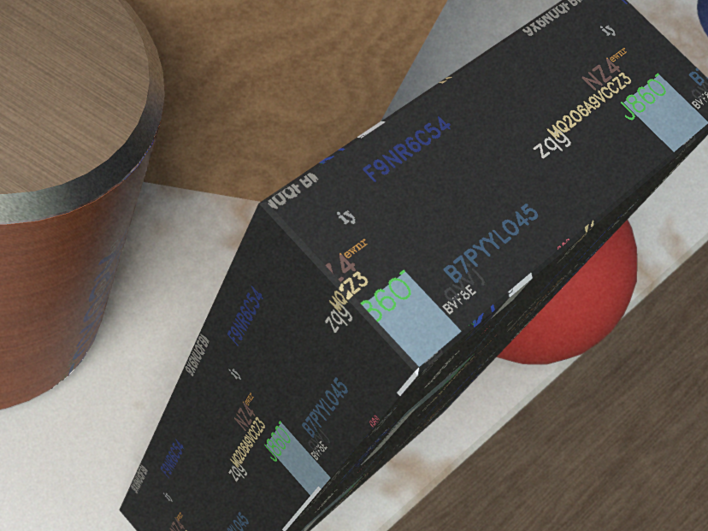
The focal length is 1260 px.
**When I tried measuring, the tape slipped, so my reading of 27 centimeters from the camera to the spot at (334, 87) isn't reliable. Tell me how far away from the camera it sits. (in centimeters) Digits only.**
34.6

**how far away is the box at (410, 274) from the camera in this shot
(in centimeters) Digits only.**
20.4

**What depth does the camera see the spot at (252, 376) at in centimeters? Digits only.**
23.7

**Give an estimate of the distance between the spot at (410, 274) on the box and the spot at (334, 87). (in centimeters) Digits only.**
15.2

